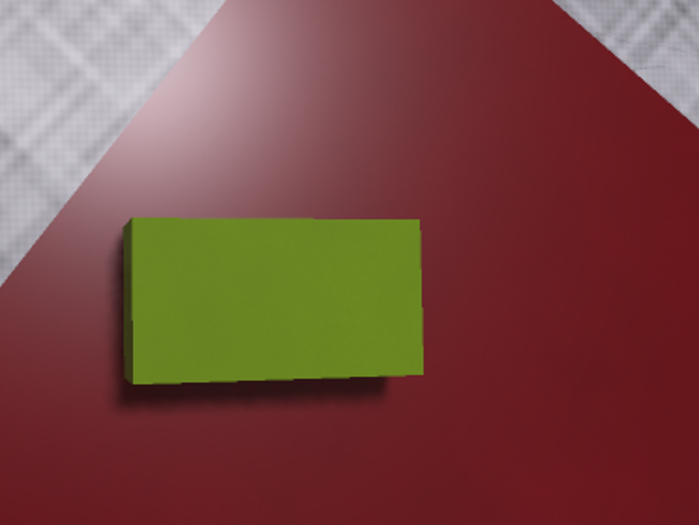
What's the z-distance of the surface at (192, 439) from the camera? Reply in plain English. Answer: Depth: 218 mm.
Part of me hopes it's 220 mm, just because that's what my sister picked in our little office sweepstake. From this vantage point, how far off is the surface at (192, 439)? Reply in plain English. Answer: The camera is 218 mm from the surface at (192, 439).
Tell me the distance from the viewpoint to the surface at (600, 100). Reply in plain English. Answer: The camera is 255 mm from the surface at (600, 100).
